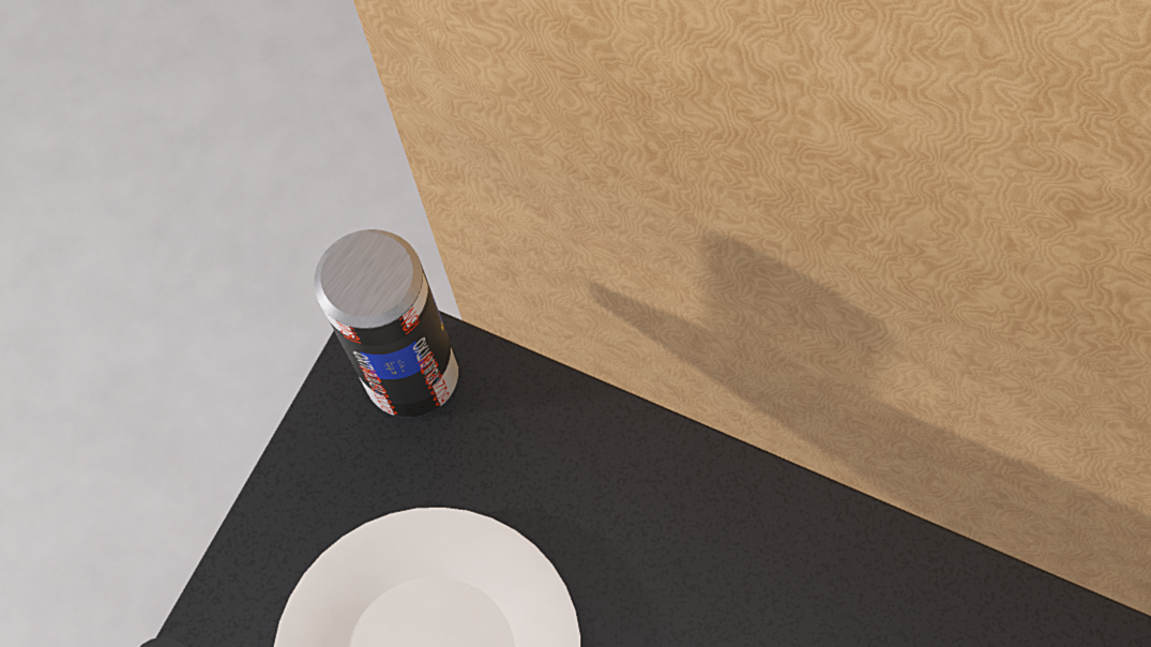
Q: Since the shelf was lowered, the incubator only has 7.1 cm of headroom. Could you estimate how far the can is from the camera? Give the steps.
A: Real span ≈ 5.1 cm
Endpoints: (344, 347), (434, 299)
Apparent span = √((434 − 344)² + (347 − 299)²) = 102 px
Focal length ≈ 1570 px
Distance = focal length × real span / apparent span = 1570 × 5.1 / 102 = 78.5 cm
